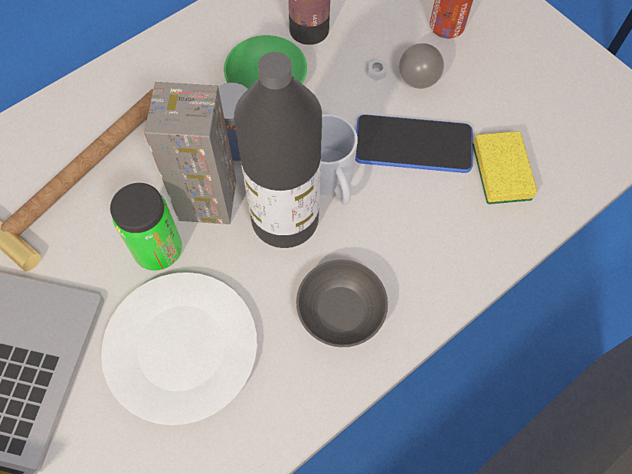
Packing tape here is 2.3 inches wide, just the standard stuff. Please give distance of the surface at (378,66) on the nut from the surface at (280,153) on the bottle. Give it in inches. A string stretched from the surface at (378,66) on the nut to the surface at (280,153) on the bottle would measure 15.2 inches.
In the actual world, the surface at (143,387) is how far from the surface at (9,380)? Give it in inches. Measured point to point, the surface at (143,387) and the surface at (9,380) are 6 inches apart.
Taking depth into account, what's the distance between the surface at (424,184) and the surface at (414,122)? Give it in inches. Taking depth into account, the surface at (424,184) and the surface at (414,122) are 3.7 inches apart.
